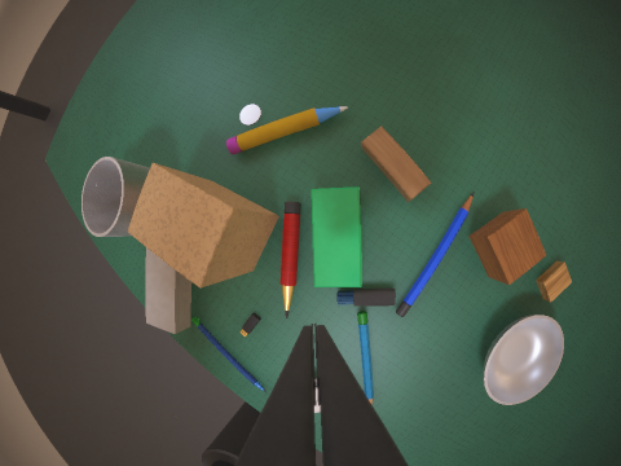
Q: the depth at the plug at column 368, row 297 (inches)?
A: 9.4 in.
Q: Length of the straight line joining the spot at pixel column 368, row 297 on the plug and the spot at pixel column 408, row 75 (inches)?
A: 8.9 in or so.
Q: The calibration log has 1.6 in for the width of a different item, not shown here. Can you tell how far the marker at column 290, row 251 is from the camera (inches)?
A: Roughly 9.9 in from the viewpoint.
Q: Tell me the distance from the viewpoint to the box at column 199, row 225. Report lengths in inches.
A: The depth is 7 in.
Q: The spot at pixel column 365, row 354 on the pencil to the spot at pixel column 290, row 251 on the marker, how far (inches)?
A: Somewhere around 4.8 in.
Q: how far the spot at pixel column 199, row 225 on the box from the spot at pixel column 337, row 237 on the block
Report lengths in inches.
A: My estimate is 4.3 in.
